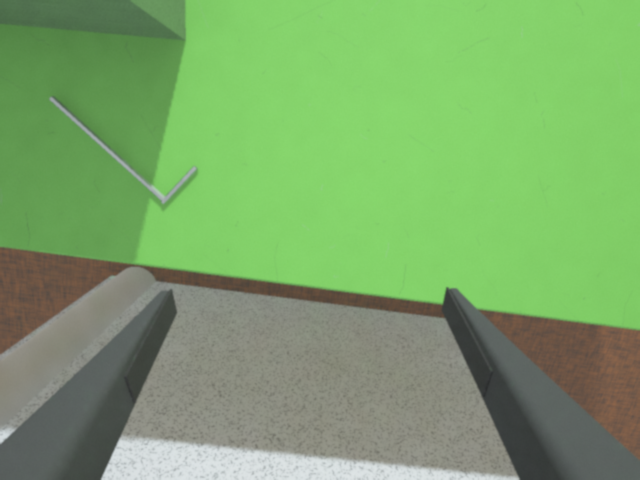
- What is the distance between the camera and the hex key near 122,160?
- About 21.5 centimeters.
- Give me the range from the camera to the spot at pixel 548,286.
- About 24.4 centimeters.
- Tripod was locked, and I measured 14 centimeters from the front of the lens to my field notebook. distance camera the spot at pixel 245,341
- About 69.6 centimeters.
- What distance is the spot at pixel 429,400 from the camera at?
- About 61.1 centimeters.
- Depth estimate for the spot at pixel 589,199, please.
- About 22.9 centimeters.
